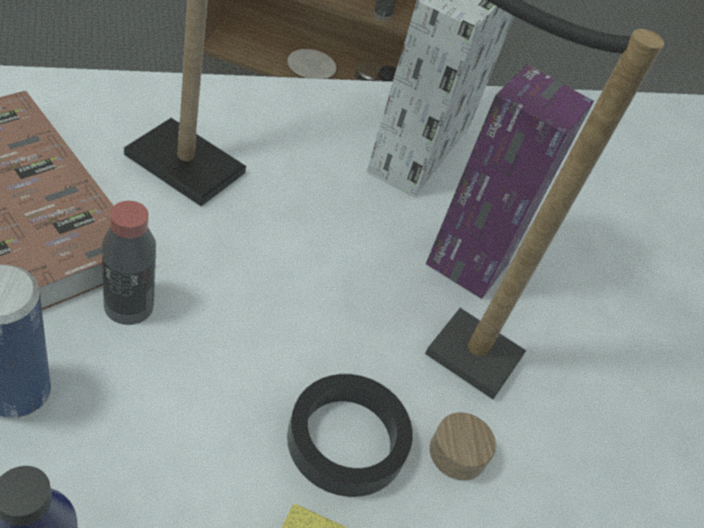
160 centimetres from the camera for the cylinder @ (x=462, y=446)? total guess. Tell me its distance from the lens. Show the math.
Physical span: about 5.1 cm
Edges: (437, 429), (488, 463)
Apparent span = sqrt((488 - 437)^2 + (463 - 429)^2) = 61 px
Focal length: about 830 px
Distance from the camera = focal length * physical span / apparent span = 830 * 5.1 / 61 = 69.4 cm
